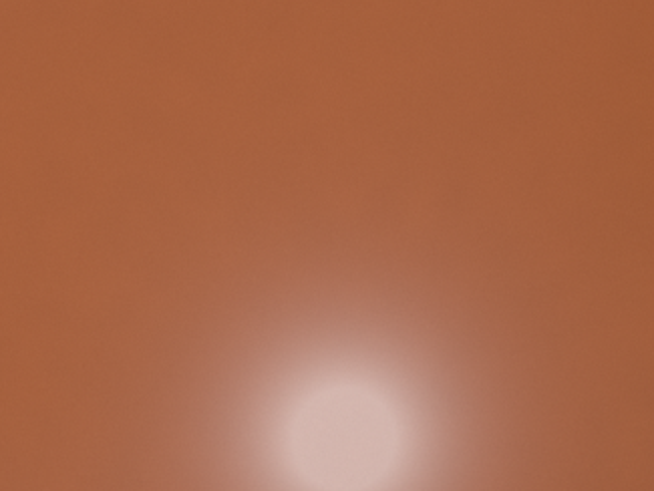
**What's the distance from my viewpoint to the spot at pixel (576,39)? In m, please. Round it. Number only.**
0.14

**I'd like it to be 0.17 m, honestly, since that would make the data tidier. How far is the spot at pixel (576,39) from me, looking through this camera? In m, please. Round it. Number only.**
0.14

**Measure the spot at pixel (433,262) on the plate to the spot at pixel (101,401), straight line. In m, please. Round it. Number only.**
0.04

